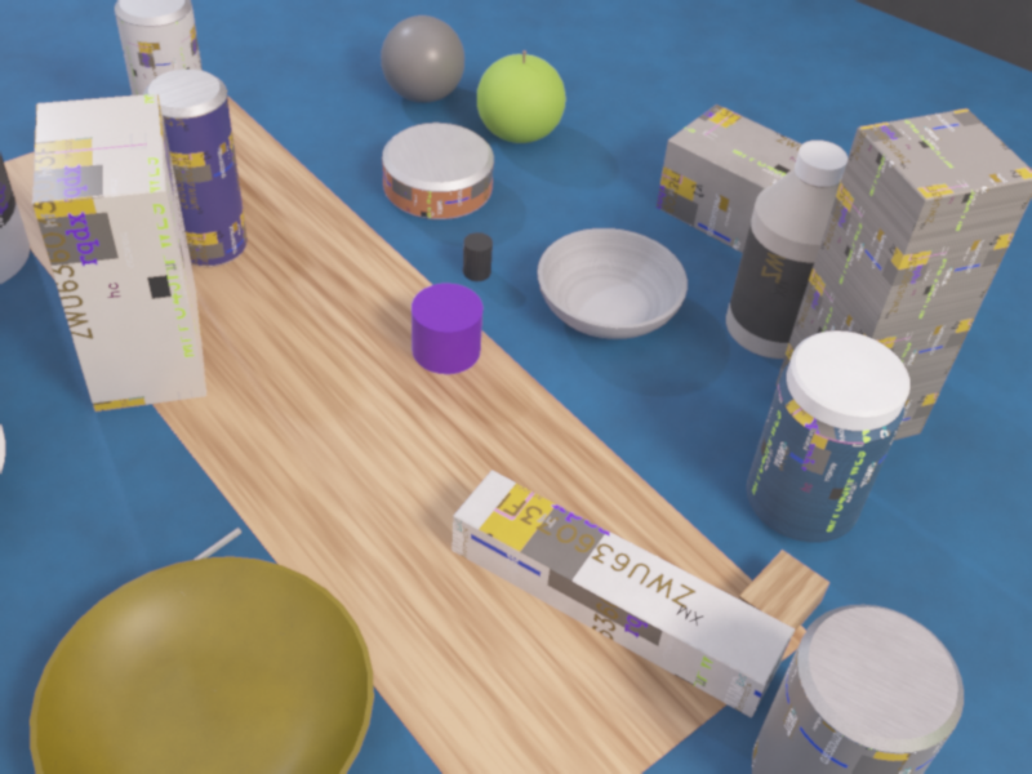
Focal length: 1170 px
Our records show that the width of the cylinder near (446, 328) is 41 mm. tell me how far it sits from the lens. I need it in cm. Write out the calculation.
Actual size ≈ 4.1 cm (your figure)
Edge pixels: (412, 328), (481, 328)
Size in the image = 481 - 412 = 69 px
Depth = focal length × actual size / size in the image = 1170 × 4.1 / 69 = 69.5 cm
